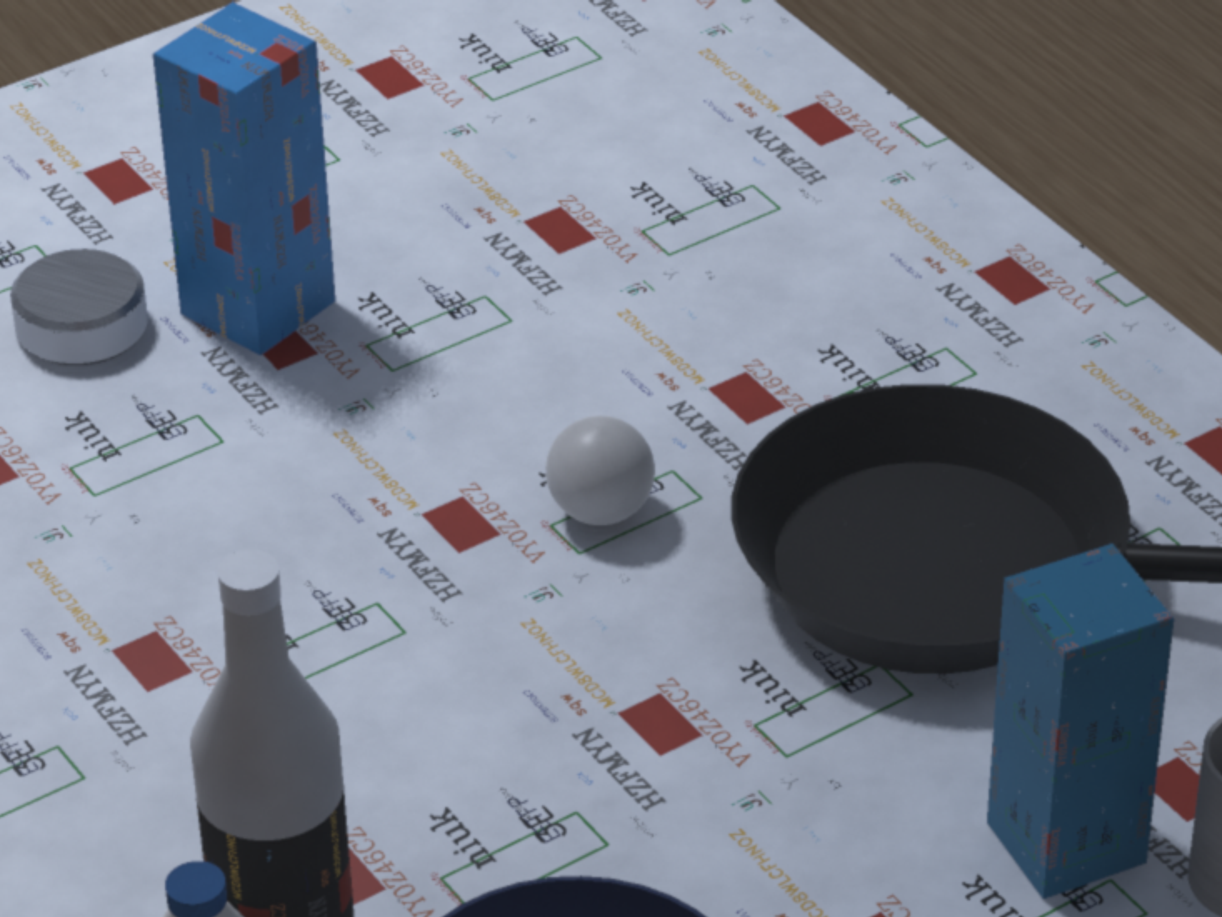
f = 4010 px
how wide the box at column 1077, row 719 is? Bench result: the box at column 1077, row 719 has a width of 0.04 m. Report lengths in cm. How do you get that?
Physical span = 4.0 cm (as stated)
So the width is 4.0 cm.
